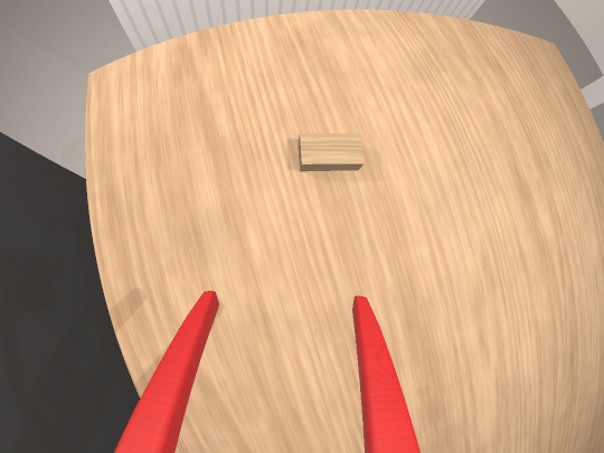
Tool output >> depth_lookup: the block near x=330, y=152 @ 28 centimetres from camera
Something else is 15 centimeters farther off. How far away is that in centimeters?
43 centimeters
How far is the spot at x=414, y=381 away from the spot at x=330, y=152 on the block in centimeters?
around 27.2 centimeters
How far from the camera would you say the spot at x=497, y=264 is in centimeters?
around 30.7 centimeters
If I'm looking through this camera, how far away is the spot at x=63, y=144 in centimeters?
around 105.1 centimeters
